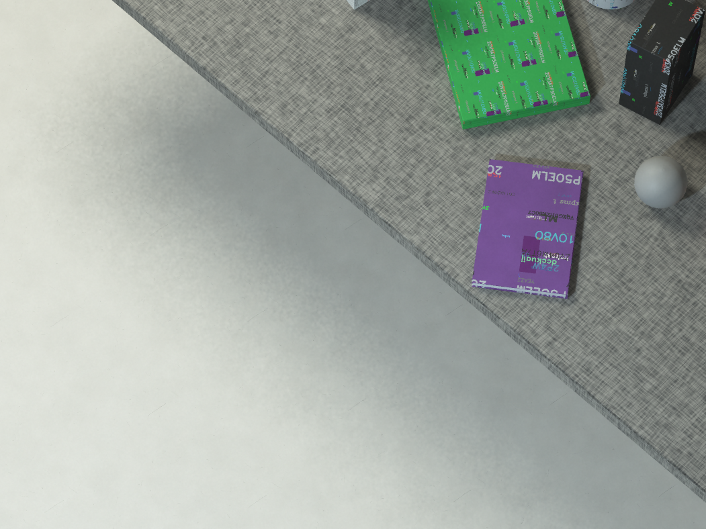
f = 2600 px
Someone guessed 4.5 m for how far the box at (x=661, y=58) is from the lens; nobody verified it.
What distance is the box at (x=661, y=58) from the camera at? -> Approx. 3.22 m.
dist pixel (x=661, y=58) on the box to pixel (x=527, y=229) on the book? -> Approx. 0.27 m.
